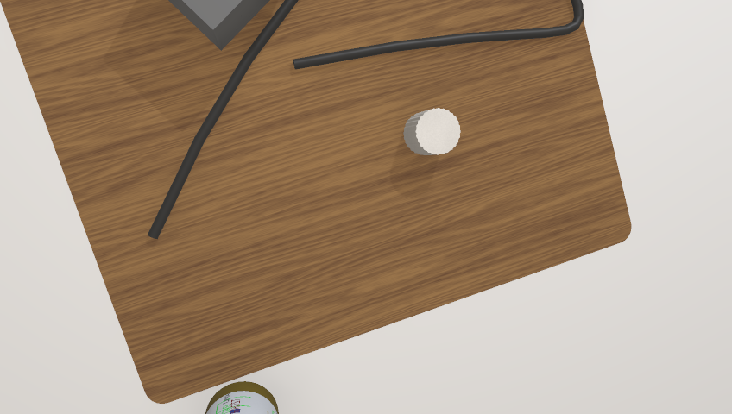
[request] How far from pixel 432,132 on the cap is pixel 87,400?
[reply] Estimated: 0.26 metres.
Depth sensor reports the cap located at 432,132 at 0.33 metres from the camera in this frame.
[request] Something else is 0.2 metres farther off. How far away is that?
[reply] It works out to 0.53 metres.
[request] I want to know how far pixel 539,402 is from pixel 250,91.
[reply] It comes to 0.28 metres.
